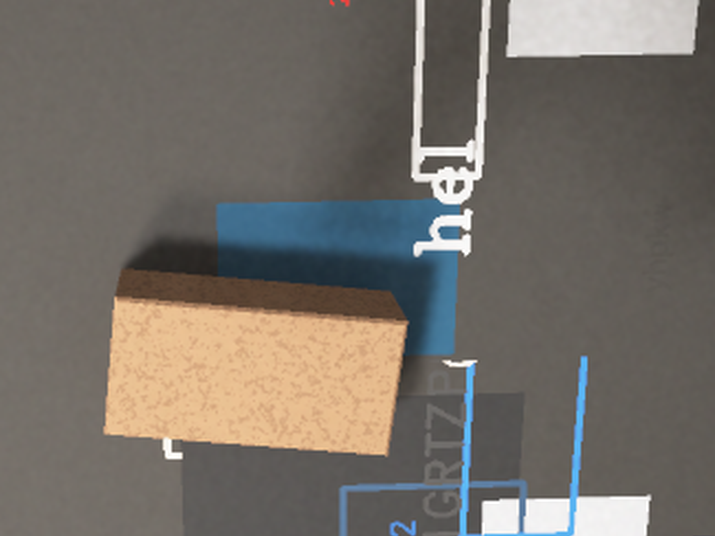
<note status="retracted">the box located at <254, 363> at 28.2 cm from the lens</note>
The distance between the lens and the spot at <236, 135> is 25.1 cm.
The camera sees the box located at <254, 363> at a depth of 24.3 cm.
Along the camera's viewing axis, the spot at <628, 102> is 26.3 cm out.
